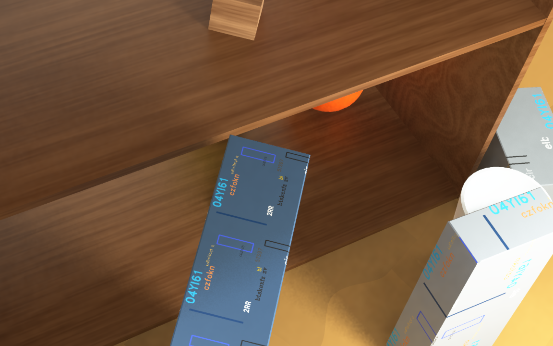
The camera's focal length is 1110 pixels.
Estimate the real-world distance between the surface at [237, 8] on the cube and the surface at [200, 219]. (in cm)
26.9 centimeters

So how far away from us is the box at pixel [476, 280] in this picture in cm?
82.8 centimeters

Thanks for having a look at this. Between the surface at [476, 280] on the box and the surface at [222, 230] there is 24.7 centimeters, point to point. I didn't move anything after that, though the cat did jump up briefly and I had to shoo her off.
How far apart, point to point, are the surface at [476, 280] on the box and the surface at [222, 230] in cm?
24.7 centimeters

